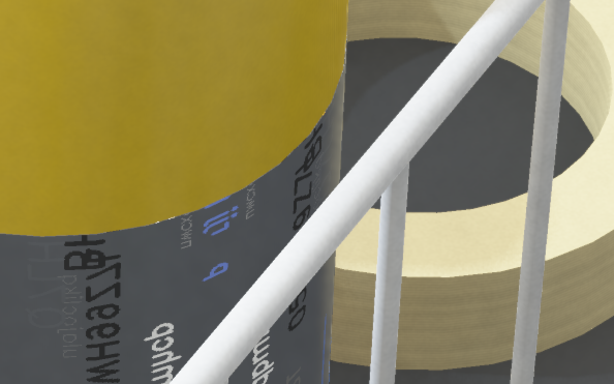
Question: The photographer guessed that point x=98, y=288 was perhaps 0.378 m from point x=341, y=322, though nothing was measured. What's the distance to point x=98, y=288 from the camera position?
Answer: 0.648 m

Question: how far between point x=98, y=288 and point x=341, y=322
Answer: 0.19 m

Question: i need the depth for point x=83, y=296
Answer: 0.649 m

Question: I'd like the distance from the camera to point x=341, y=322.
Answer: 0.834 m

